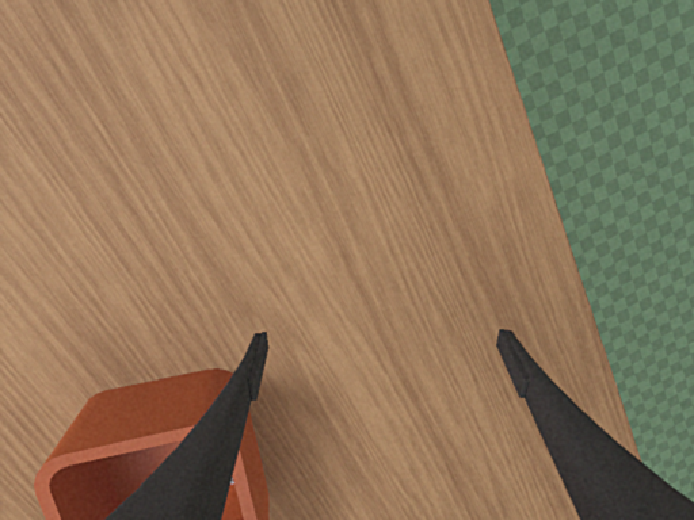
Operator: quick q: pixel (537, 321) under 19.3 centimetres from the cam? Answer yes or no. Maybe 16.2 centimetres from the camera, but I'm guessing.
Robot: No.
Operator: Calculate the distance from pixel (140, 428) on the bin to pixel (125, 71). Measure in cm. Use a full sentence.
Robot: Going straight from pixel (140, 428) on the bin to pixel (125, 71) covers 16.8 centimetres.
